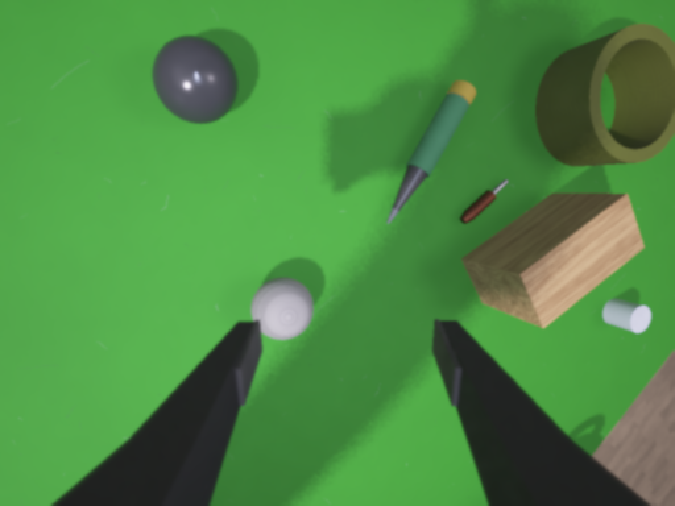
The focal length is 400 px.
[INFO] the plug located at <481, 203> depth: 304 millimeters.
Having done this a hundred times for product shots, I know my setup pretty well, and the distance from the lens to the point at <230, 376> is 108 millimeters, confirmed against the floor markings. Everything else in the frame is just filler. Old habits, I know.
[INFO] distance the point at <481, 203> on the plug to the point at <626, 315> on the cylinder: 183 millimeters.
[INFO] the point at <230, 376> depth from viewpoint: 108 millimeters.
